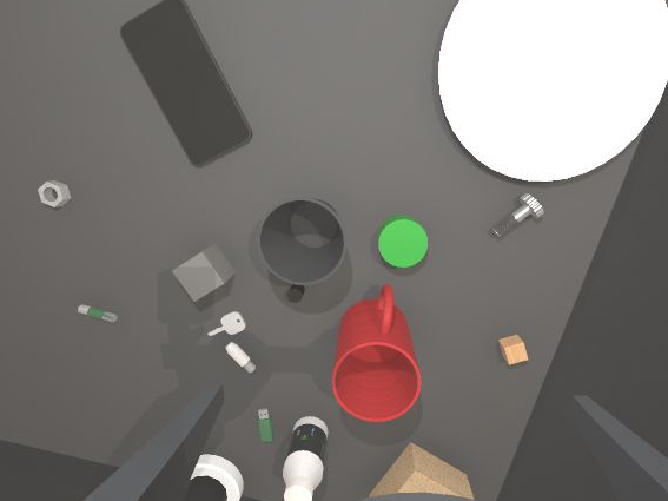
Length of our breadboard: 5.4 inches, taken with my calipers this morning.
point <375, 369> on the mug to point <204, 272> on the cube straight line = 8.9 inches.
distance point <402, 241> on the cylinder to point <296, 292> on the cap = 5.3 inches.
